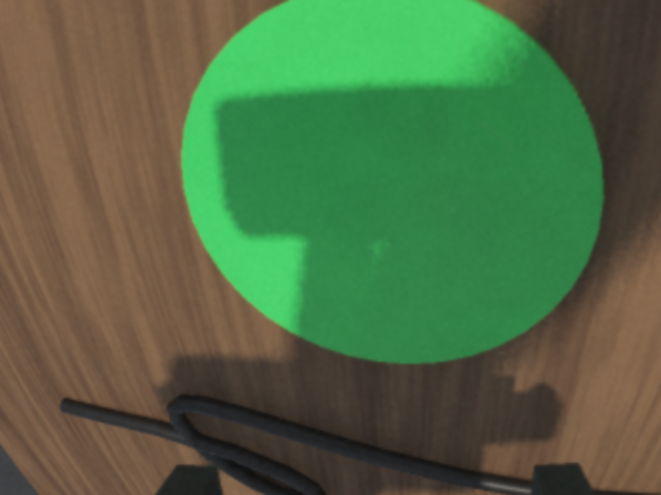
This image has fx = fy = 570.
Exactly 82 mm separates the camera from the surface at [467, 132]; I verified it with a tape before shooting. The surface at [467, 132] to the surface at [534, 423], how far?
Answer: I get 70 mm.
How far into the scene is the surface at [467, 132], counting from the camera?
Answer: According to the information above, 82 mm.
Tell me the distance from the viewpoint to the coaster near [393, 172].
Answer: The camera is 89 mm from the coaster near [393, 172].
